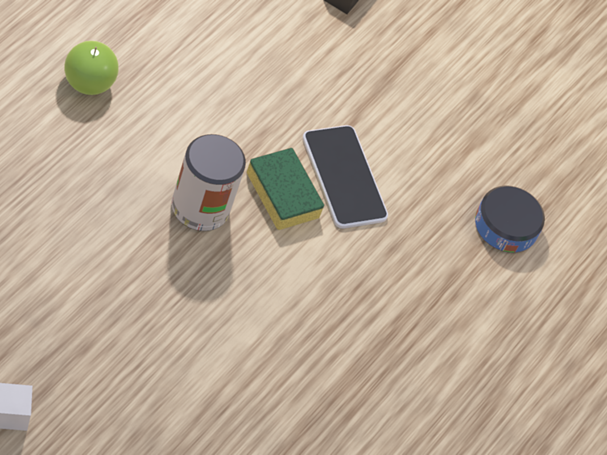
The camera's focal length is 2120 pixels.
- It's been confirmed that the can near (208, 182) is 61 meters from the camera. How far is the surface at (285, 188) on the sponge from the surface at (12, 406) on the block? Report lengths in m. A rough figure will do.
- 0.5 meters
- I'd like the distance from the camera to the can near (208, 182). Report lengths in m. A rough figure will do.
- 61 meters can't be right. It looks like about 2.5 meters.
